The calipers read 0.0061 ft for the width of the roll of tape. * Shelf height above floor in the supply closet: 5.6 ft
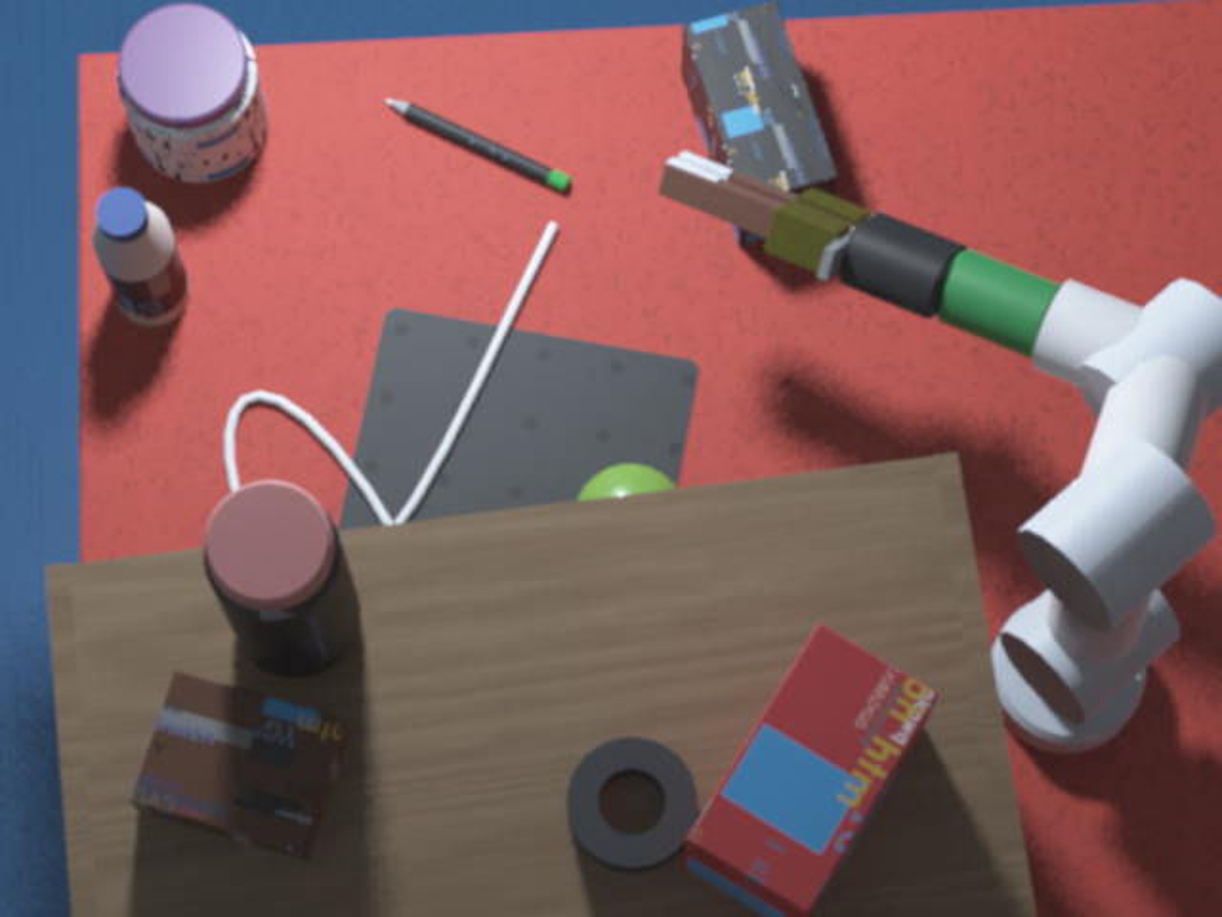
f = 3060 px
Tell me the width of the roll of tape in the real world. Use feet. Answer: About 0.2 ft, going by the photo. Is 0.0061 ft a typo?
